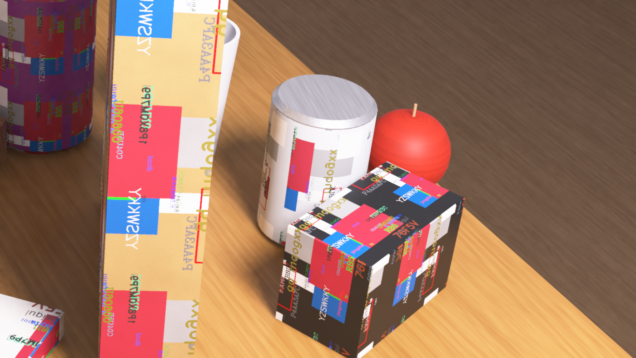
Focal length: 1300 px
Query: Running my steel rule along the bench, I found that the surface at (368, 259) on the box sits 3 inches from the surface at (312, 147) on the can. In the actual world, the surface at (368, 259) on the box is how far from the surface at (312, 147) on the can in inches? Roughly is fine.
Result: I'll go with the given 3 inches.
